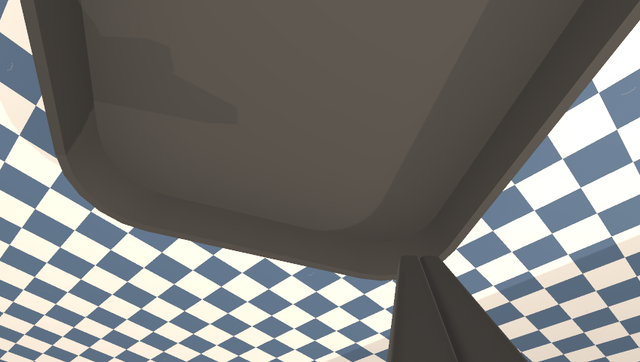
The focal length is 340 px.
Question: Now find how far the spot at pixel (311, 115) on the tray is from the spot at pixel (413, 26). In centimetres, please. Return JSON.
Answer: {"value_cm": 5}

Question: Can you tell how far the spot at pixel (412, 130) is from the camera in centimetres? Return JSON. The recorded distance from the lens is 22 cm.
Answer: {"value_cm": 22}

